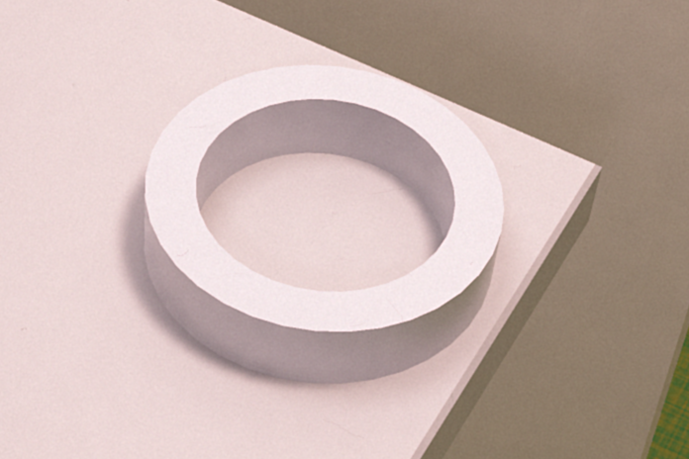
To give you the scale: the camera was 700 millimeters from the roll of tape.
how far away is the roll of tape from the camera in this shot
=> 700 millimeters.
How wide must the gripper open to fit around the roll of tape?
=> Around 116 millimeters.
